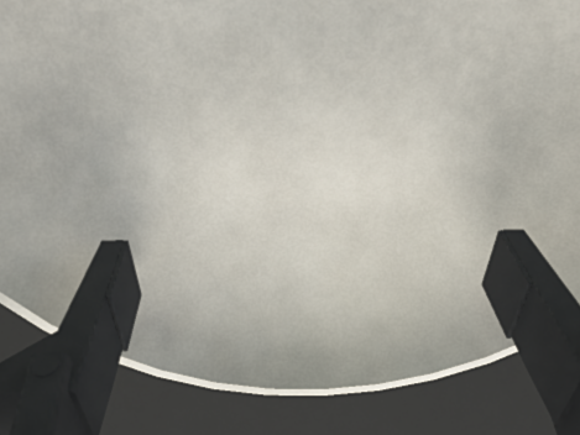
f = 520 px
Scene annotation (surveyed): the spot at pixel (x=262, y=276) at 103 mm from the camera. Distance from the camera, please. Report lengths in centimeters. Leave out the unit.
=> 10.3
